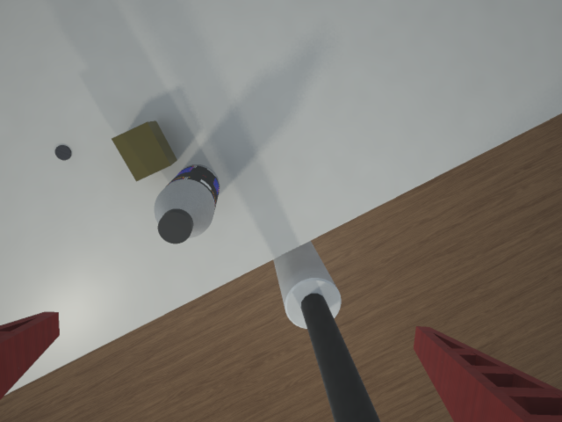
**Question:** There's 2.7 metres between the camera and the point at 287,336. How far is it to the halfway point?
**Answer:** 1.35 metres.

